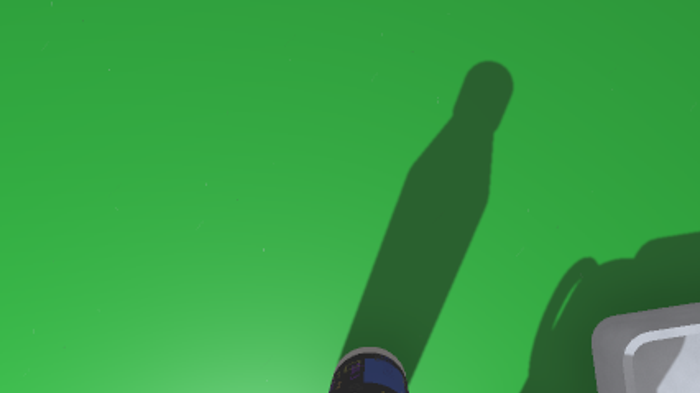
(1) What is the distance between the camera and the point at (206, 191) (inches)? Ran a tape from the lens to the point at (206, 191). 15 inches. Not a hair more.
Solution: 15 inches.
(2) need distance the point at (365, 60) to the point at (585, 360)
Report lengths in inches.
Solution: Approximately 10.9 inches.
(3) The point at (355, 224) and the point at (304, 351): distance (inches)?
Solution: Approximately 4 inches.
